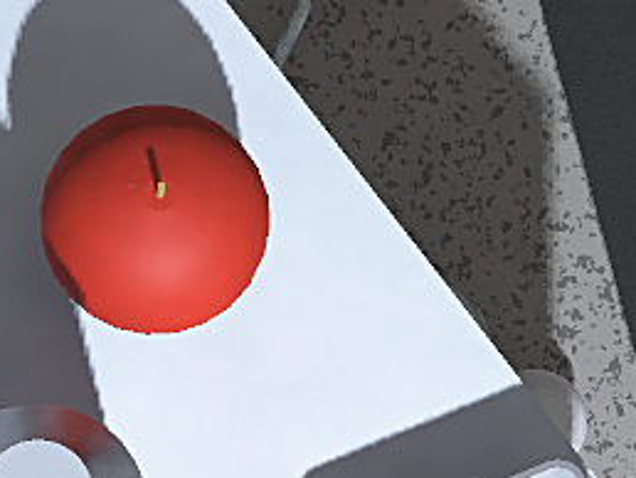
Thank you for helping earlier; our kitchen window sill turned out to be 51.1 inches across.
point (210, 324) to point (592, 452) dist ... 16.3 inches.
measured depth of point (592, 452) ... 47 inches.
